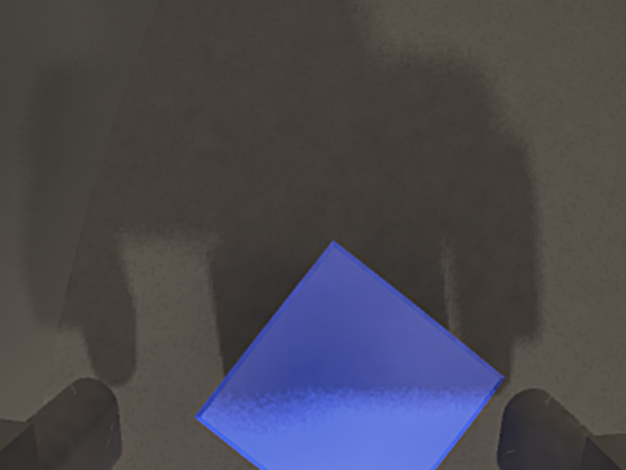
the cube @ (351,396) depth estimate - 10.1 centimetres
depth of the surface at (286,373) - 10.2 centimetres
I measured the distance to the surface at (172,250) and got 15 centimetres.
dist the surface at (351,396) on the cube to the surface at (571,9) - 15 centimetres
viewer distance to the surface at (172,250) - 15 centimetres
